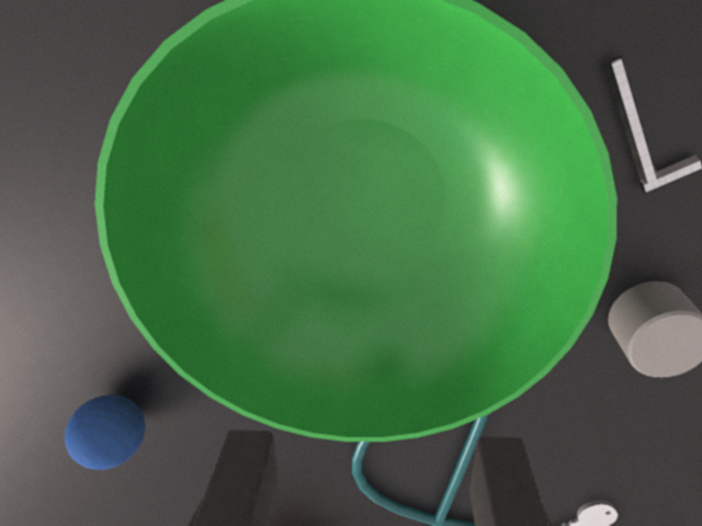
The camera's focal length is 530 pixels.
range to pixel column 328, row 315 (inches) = 11.1
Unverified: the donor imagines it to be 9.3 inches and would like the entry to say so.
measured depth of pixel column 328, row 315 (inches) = 11.1
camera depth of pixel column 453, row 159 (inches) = 9.6
